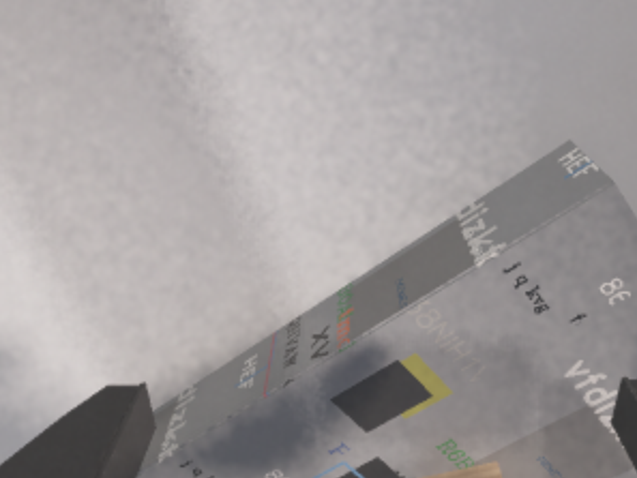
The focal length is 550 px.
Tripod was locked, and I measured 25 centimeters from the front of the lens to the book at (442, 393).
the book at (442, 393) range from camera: 25 centimeters.
